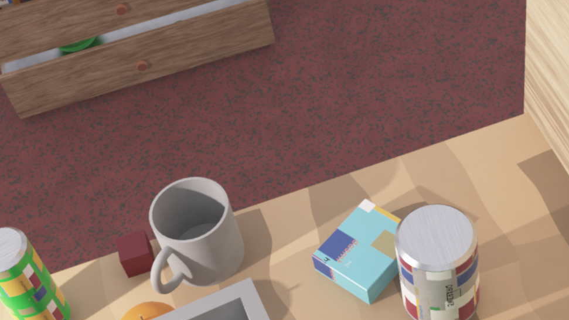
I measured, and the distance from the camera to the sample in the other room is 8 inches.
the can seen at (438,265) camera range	34.3 inches
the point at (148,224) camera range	87.7 inches
